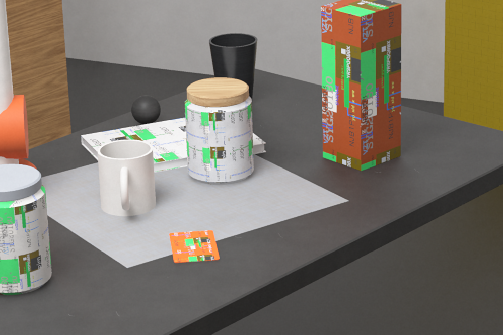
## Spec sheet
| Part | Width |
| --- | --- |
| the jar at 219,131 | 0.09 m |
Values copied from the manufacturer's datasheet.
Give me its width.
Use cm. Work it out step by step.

Actual span = 9.0 cm (your figure)
Answer: 9.0 cm
